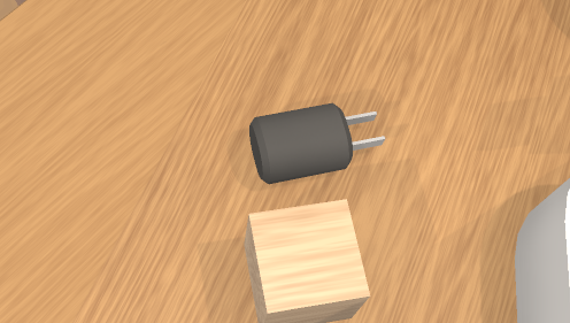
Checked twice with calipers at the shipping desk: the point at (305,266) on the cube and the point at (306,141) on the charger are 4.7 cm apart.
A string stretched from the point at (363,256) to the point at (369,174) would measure 3.1 cm.
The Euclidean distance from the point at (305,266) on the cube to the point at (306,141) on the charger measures 4.7 cm.
